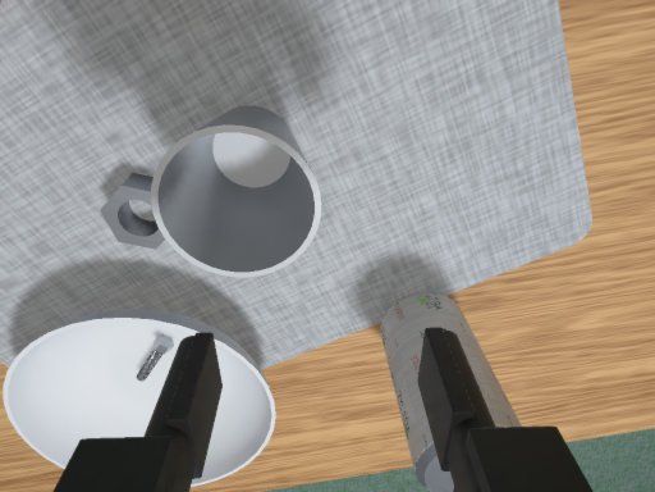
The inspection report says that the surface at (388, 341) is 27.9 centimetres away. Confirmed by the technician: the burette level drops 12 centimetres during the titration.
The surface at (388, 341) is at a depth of 27.9 centimetres.
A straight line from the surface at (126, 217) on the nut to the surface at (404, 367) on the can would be 18 centimetres long.
